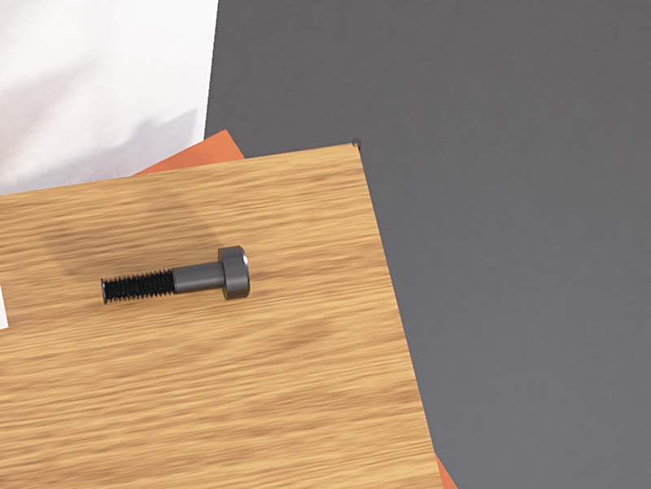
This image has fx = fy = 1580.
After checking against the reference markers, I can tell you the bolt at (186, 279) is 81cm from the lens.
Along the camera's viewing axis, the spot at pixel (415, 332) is 183.2cm out.
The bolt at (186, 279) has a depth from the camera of 81cm.
